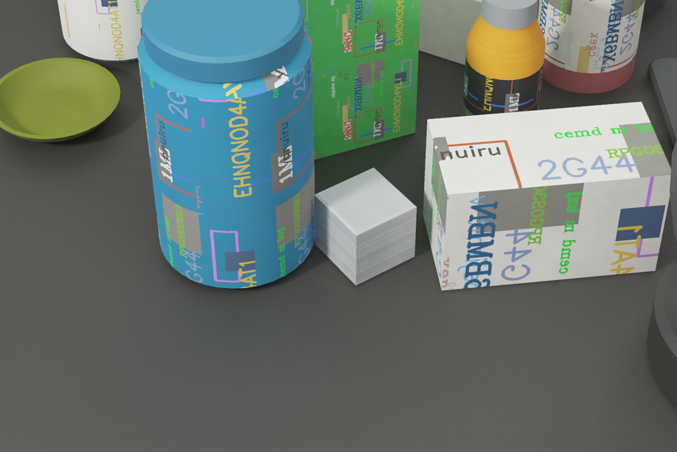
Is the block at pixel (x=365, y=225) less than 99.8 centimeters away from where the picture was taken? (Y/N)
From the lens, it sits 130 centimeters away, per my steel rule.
N
